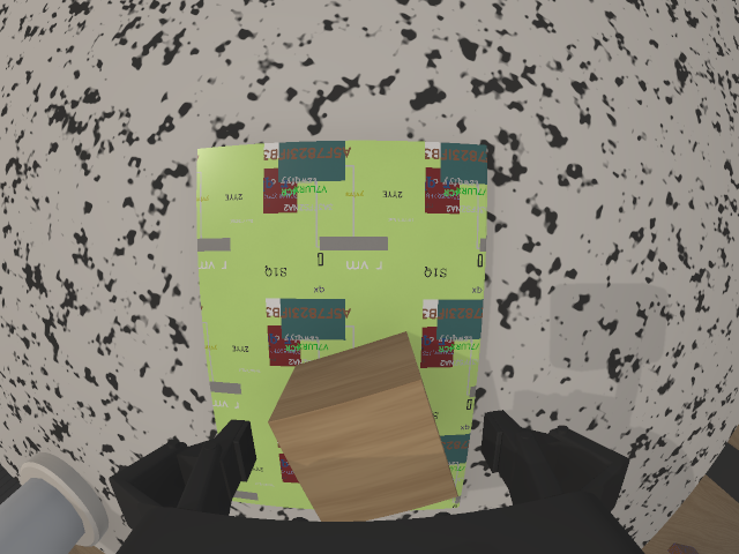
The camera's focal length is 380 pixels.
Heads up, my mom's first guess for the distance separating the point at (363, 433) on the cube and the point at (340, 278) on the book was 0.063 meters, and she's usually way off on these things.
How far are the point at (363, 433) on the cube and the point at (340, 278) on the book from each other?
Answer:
It's about 0.073 meters.
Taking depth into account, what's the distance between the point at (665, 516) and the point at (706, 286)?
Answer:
They're about 0.212 meters apart.
